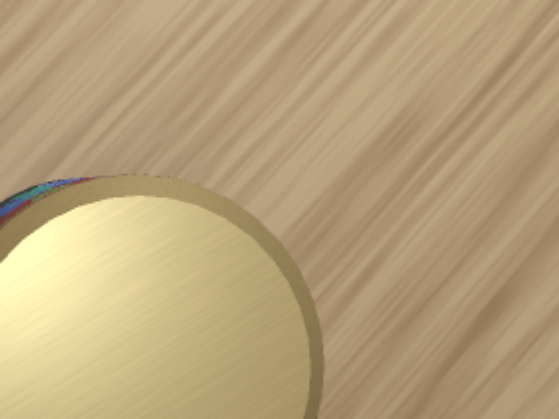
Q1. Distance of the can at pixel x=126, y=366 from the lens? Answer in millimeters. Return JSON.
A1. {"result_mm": 235}

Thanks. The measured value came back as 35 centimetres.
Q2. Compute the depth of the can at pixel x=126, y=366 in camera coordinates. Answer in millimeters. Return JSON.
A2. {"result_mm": 350}

